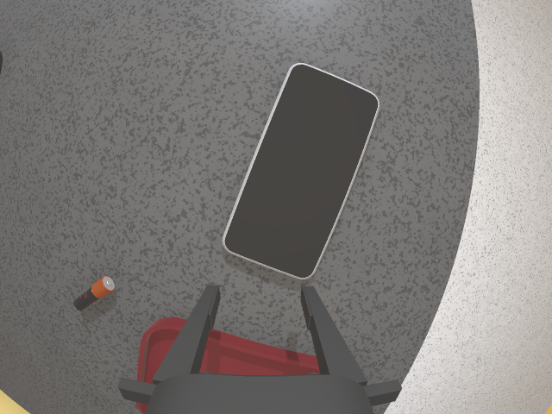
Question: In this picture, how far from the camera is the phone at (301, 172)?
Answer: approx. 17.5cm

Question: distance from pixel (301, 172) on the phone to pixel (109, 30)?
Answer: approx. 21.4cm

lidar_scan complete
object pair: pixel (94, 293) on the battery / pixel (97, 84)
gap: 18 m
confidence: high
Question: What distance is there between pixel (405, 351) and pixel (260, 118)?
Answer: approx. 23.7cm

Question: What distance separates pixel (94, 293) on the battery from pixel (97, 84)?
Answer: It looks closer to 17.8cm, so I'd double-check that 18 m.

